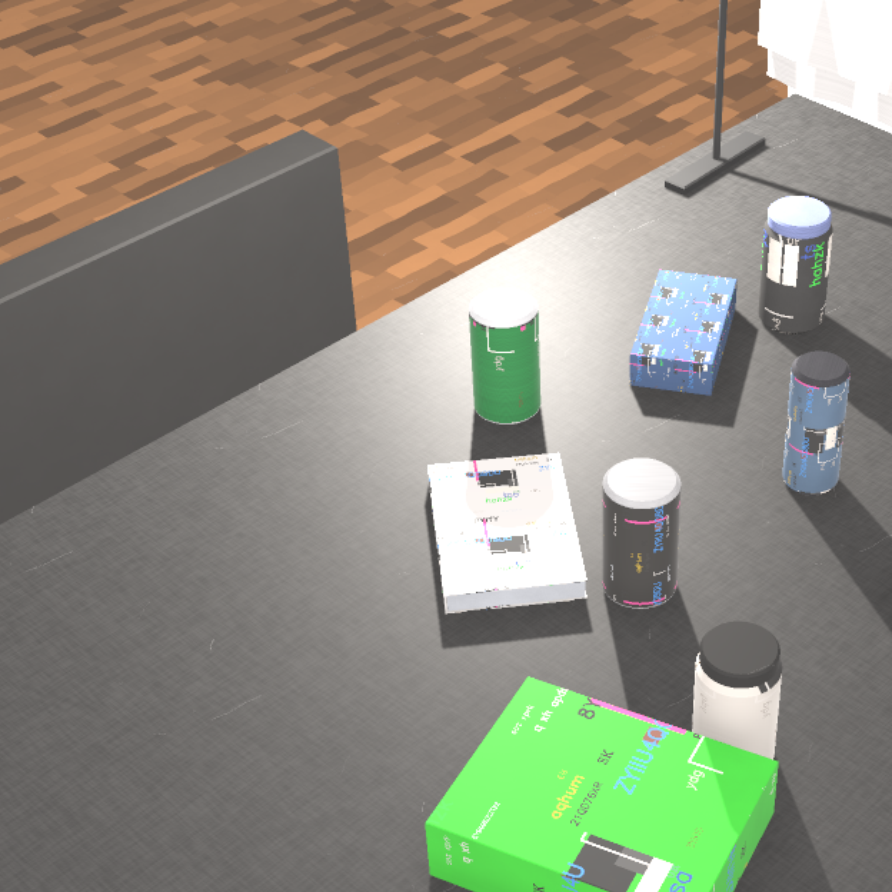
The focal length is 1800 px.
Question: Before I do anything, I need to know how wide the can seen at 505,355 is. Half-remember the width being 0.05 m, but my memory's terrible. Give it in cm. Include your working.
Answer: Distance from the camera ≈ 171.8 cm
Opposite edges: (471, 356), (539, 354)
Apparent span = √((539 - 471)² + (356 - 354)²) = 68 px
Real span = distance from the camera × apparent span / focal length = 171.8 × 68 / 1800 = 6.5 cm
